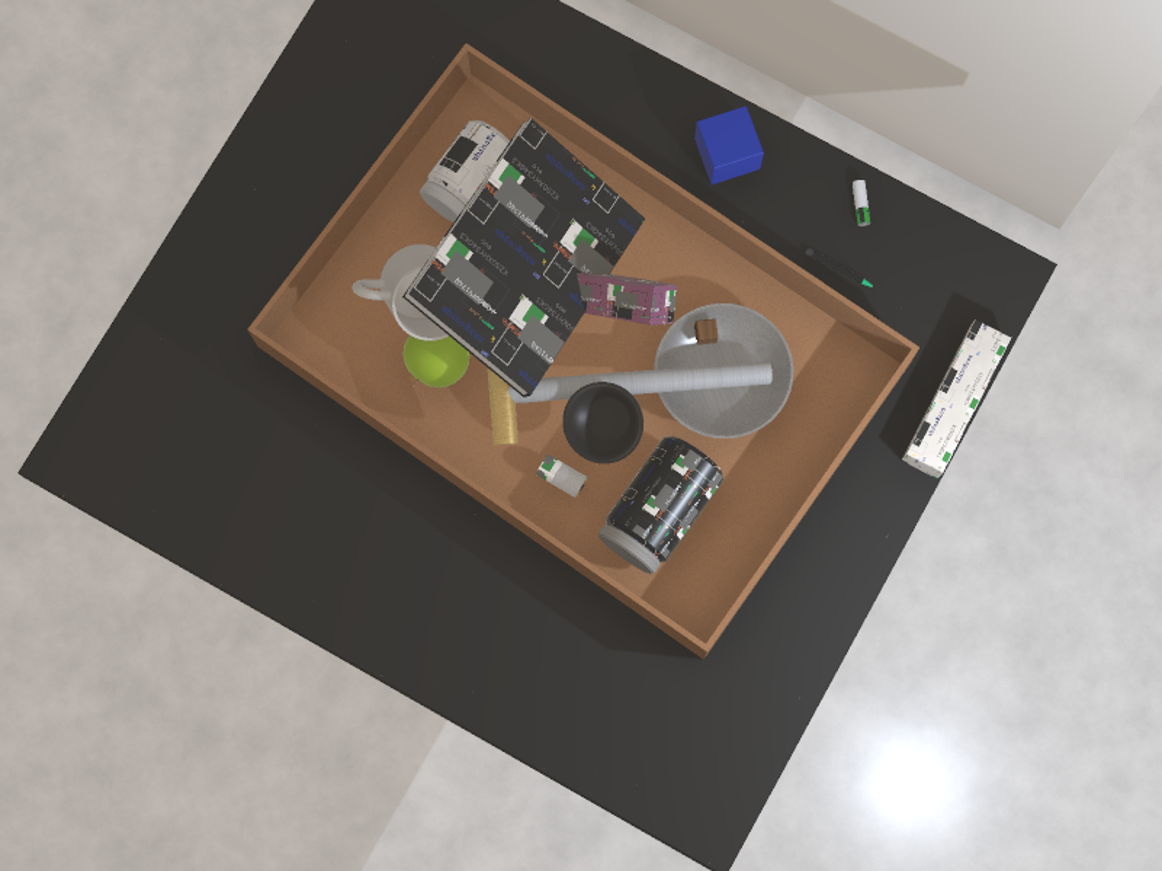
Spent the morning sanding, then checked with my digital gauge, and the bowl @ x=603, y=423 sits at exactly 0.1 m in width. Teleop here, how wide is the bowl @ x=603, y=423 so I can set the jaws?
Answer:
0.1 m, going by the figure you gave.
